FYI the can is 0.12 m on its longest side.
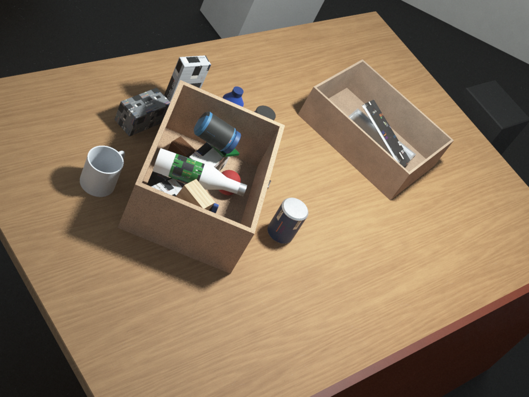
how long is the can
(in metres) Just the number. 0.12
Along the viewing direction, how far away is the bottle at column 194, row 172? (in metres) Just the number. 2.08
